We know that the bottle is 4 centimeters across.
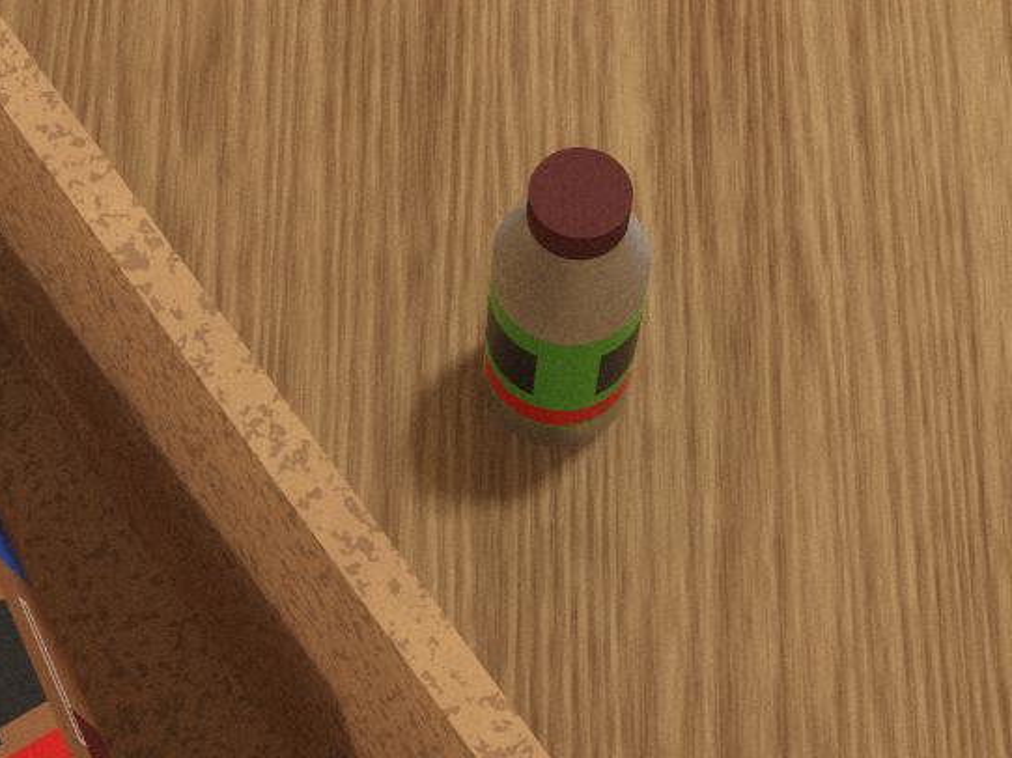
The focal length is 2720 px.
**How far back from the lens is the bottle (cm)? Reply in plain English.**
The bottle sits 69.6 centimeters from the camera.

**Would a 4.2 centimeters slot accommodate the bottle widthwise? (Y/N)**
Y

